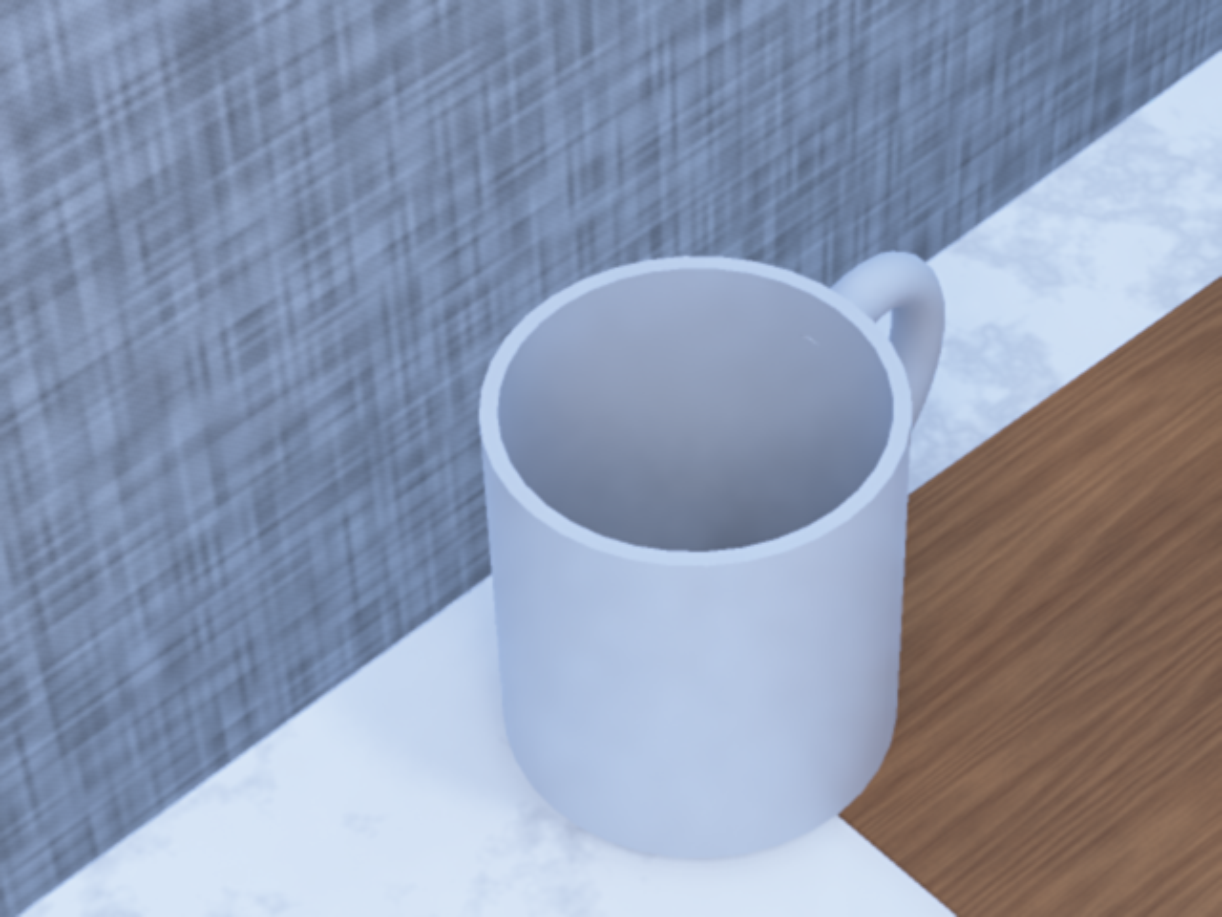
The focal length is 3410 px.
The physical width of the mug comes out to 69 millimetres.
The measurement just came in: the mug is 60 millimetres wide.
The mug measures 60 millimetres across.
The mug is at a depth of 539 millimetres.
